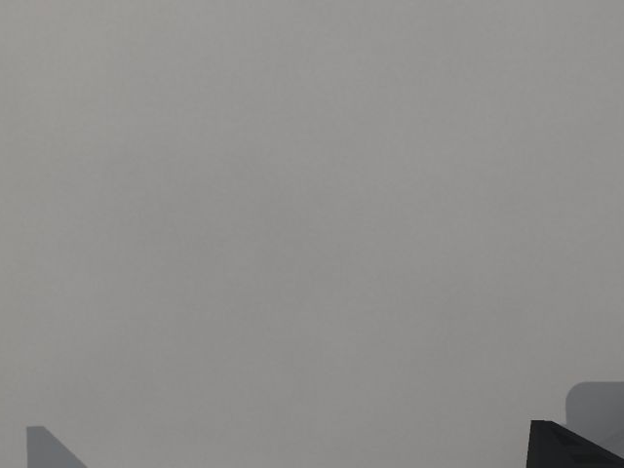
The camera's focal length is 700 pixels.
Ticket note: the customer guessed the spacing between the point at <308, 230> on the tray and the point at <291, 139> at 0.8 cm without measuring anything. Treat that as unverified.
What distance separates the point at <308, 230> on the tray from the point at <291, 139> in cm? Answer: 1.8 cm
